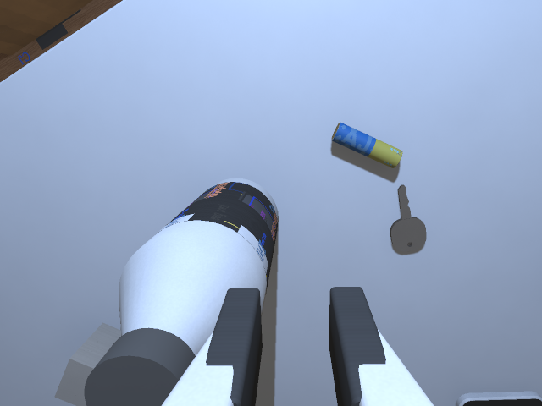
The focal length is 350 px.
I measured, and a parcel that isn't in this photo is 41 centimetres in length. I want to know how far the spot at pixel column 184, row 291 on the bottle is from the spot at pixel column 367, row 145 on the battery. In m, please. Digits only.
0.165
